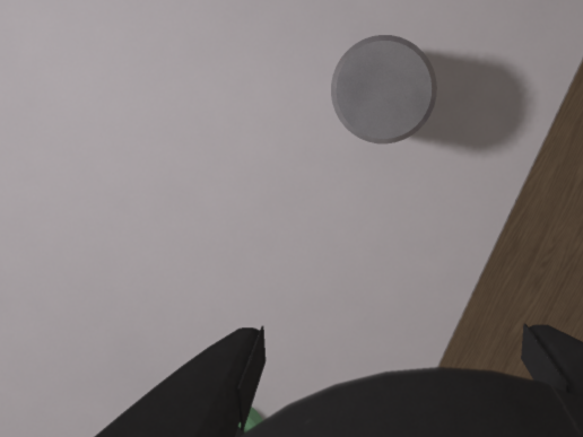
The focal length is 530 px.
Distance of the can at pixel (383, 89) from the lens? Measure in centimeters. 36cm
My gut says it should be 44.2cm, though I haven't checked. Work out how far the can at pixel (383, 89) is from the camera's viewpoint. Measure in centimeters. 36cm
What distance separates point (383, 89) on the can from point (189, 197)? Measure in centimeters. 23.5cm
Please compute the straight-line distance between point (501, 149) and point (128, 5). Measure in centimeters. 35.4cm
